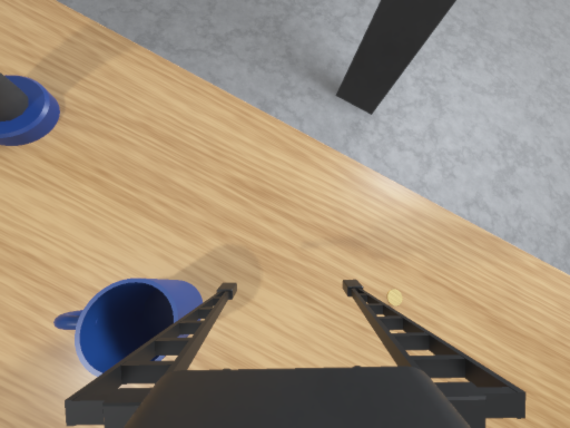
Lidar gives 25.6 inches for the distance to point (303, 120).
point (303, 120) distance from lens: 25.6 inches.
